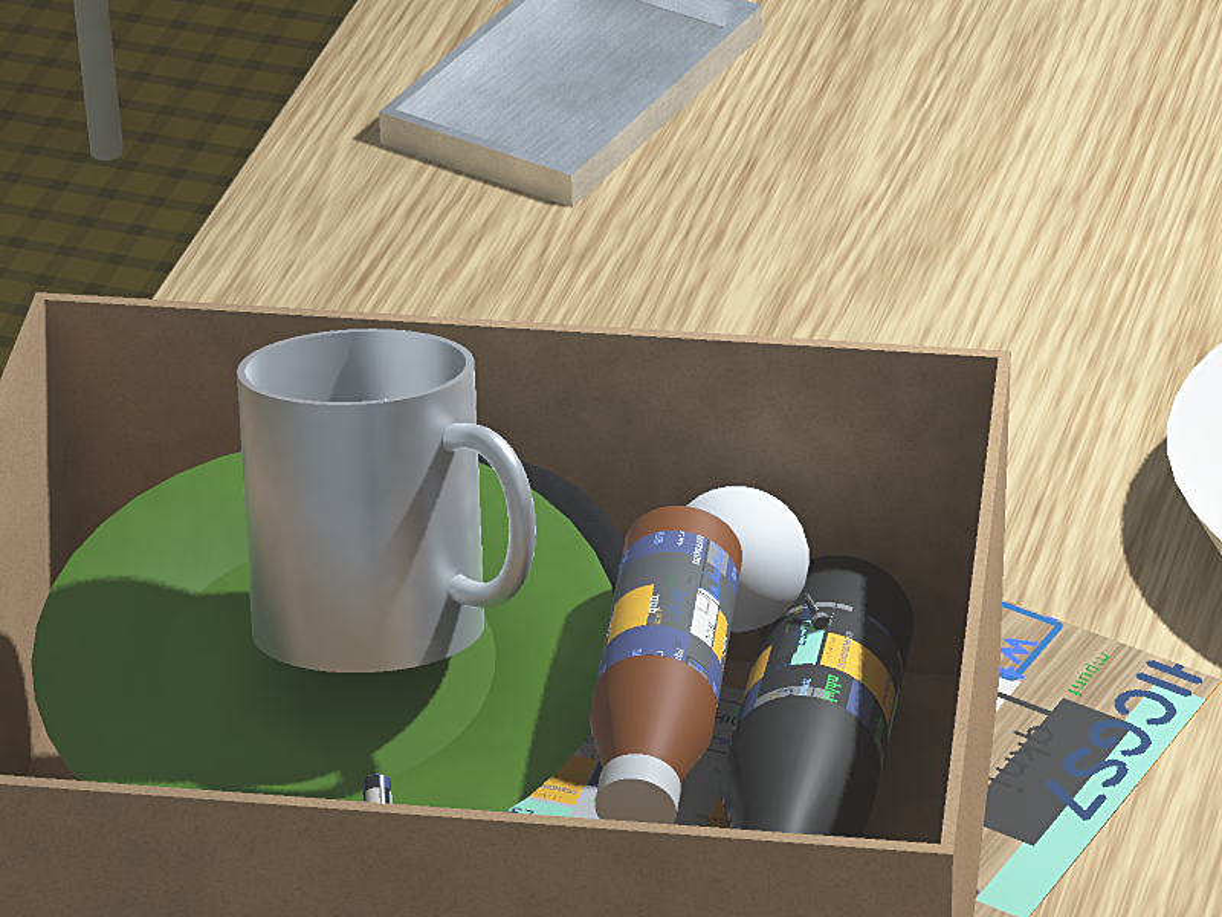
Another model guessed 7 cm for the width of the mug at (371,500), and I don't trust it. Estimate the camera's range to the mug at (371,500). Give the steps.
Real size ≈ 11.3 cm
Edges: (244, 507), (531, 490)
Apparent size = √((531 - 244)² + (507 - 490)²) = 288 px
Focal length ≈ 4560 px
Depth = focal length · real size / apparent size = 4560 · 11.3 / 288 = 178.9 cm
